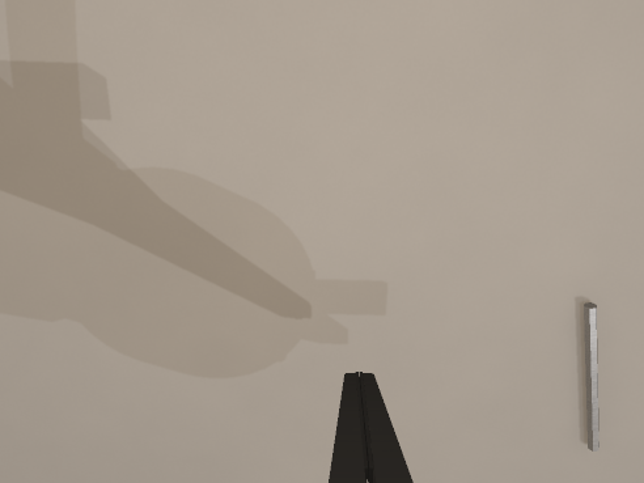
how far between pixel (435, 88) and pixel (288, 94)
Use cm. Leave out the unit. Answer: 3.9
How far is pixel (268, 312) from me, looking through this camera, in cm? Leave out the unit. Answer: 15.1
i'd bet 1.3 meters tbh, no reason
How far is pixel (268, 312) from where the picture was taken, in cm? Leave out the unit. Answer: 15.1
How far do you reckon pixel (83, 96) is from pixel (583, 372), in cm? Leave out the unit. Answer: 17.5
